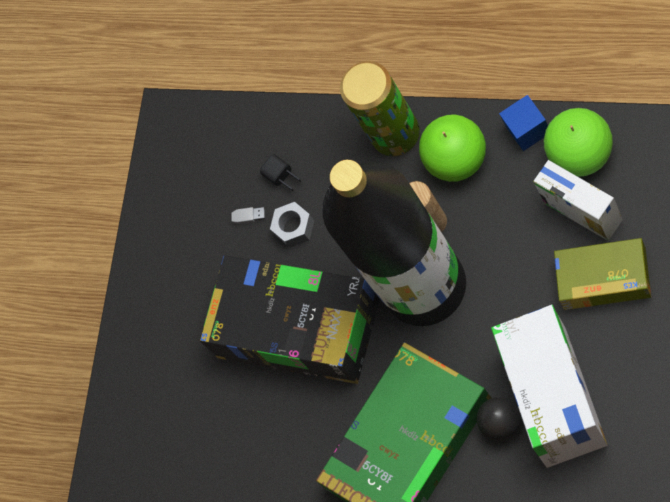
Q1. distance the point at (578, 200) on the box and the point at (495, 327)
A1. around 0.5 ft

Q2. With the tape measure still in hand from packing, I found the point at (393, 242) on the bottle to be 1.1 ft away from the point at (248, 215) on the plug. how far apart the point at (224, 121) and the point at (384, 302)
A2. around 1 ft

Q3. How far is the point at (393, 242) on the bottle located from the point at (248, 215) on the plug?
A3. 1.1 ft

